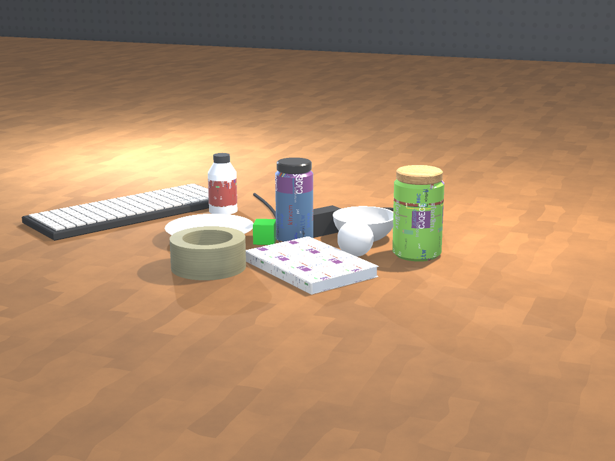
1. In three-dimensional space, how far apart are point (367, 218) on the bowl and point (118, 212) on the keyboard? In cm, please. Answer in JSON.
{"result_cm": 44}
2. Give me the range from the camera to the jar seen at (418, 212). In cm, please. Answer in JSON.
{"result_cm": 140.6}
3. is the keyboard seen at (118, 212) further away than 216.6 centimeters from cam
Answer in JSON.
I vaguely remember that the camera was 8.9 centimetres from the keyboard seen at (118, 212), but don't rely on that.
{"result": false}
